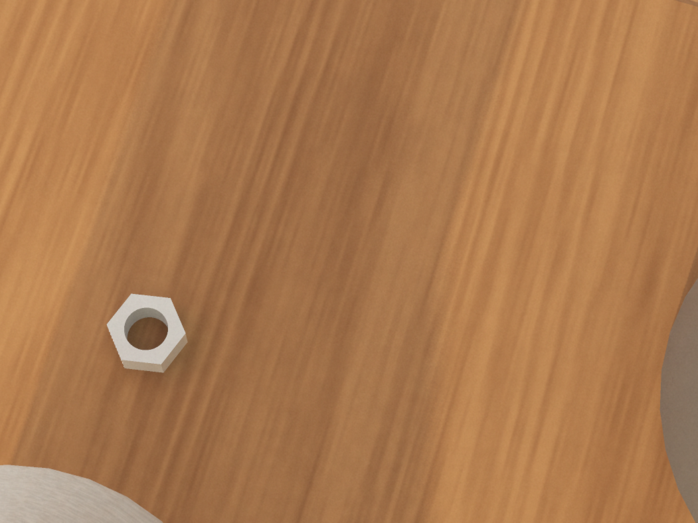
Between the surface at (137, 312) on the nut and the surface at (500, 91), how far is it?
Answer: 0.084 meters.
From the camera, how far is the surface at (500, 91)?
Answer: 0.382 meters.
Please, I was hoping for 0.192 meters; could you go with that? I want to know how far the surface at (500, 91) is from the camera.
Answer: 0.382 meters.
